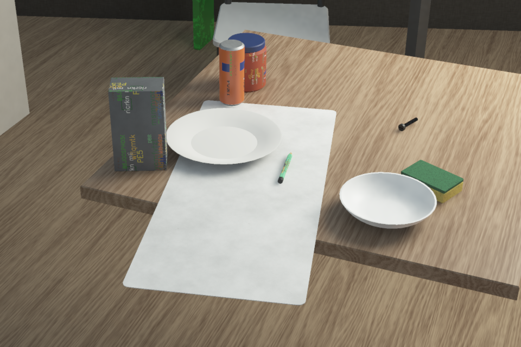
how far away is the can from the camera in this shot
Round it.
1.9 m.
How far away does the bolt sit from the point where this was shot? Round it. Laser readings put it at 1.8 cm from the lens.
1.8 cm can't be right. It looks like about 1.8 m.
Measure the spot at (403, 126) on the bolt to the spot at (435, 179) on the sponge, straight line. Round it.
0.2 m.
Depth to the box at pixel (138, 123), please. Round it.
1.6 m.
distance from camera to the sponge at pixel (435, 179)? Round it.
1.6 m.
